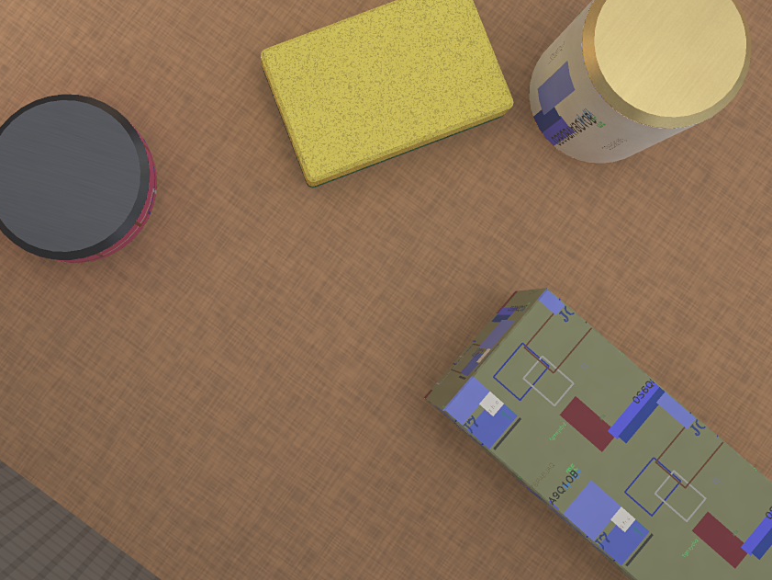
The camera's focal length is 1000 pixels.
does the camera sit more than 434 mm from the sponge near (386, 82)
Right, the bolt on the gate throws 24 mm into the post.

yes

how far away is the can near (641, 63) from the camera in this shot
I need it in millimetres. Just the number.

431

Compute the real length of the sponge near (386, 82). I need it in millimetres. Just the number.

114

